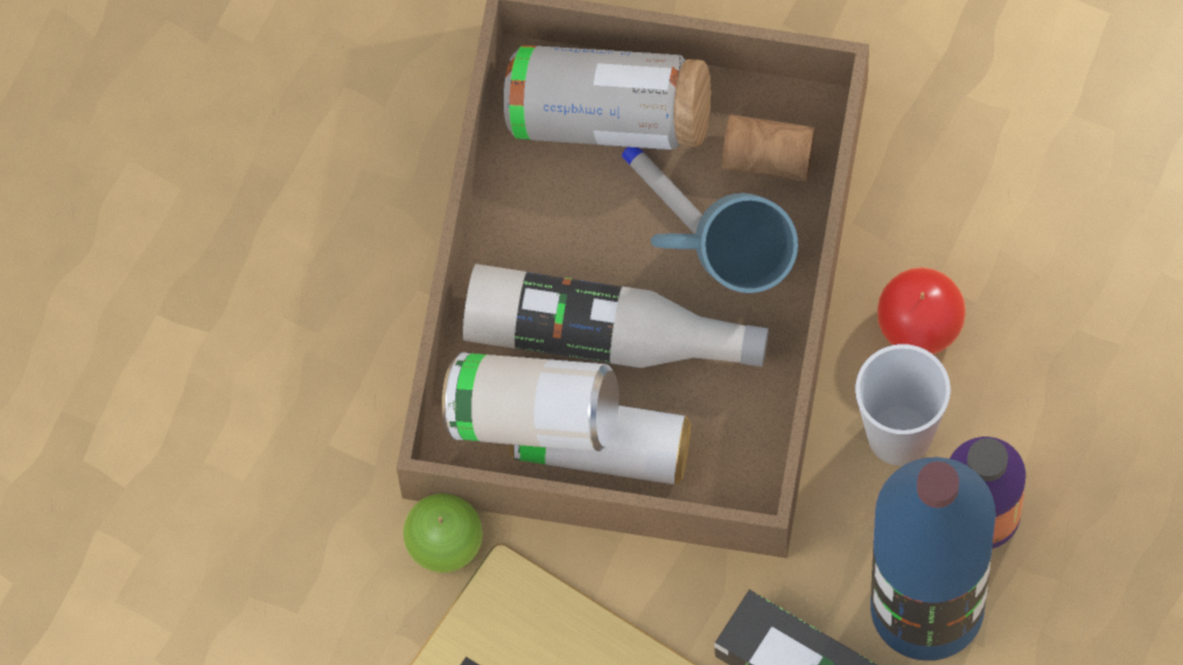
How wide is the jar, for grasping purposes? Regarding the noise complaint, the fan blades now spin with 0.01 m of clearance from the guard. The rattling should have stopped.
Around 0.07 m
